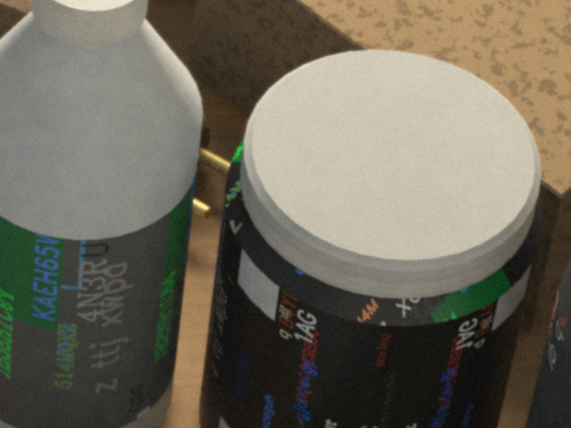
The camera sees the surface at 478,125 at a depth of 0.86 metres.
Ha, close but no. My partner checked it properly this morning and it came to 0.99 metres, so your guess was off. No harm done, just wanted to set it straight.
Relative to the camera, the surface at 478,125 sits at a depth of 0.99 metres.
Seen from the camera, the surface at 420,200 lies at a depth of 0.967 metres.
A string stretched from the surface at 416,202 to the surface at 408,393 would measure 0.063 metres.
